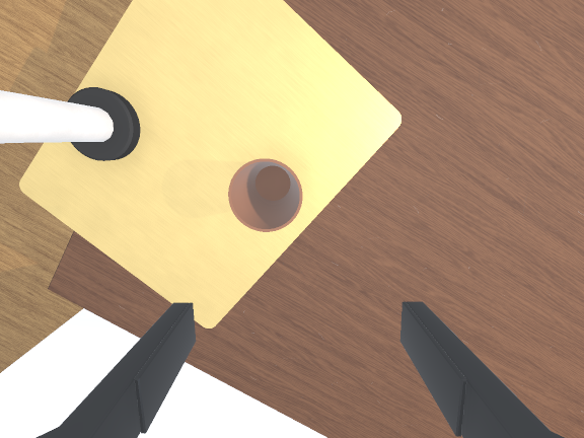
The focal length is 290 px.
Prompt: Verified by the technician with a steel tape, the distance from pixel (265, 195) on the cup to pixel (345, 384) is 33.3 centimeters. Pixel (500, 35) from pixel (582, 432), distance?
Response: Roughly 62.4 centimeters.

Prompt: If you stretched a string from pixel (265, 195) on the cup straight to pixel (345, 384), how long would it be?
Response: 33.3 centimeters.

